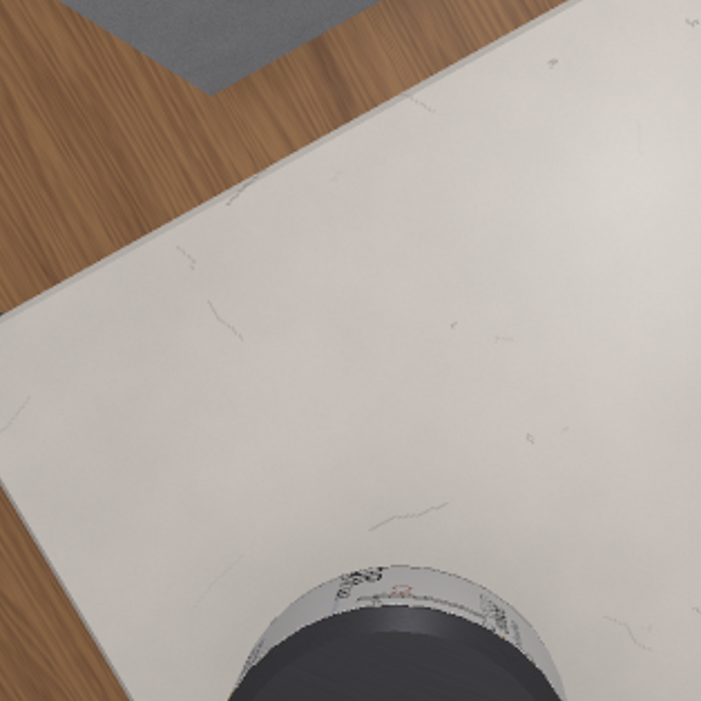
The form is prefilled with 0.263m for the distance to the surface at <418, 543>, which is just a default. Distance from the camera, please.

0.246m

